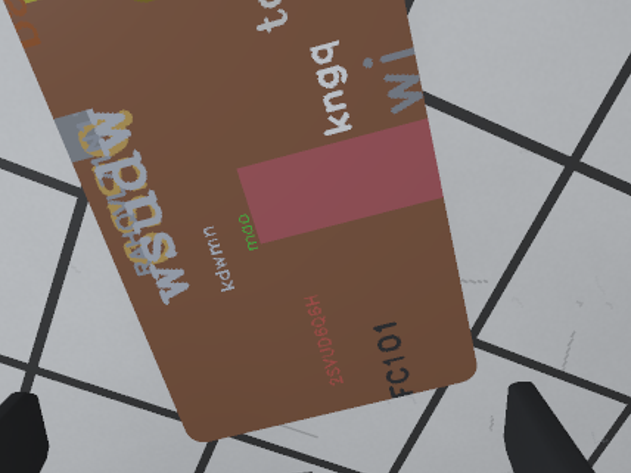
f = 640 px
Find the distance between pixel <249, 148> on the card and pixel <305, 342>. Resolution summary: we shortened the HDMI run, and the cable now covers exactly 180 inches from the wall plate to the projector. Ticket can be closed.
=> 1.4 inches
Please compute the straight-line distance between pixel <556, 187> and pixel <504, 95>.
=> 0.7 inches
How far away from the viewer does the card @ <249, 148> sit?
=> 3.8 inches
